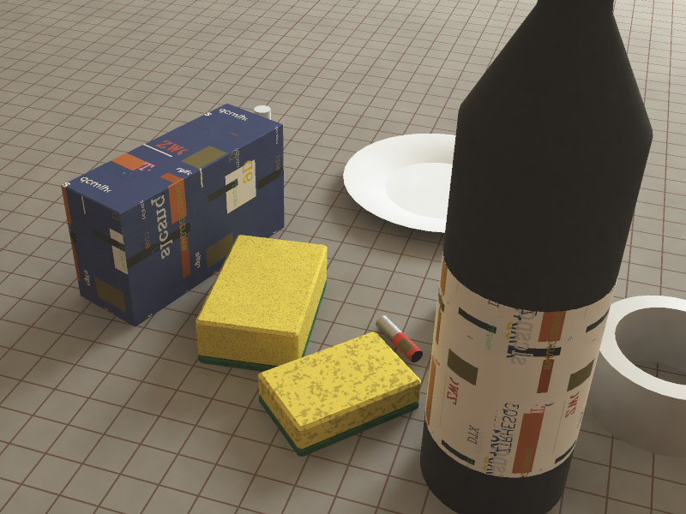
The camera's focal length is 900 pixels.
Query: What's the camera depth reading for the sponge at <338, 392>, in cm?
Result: 56.2cm.
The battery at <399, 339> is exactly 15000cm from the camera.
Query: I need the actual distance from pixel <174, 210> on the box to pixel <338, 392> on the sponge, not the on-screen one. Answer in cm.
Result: 18cm.
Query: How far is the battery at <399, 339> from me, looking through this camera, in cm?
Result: About 63cm, going by the photo. Is 15000cm a typo?
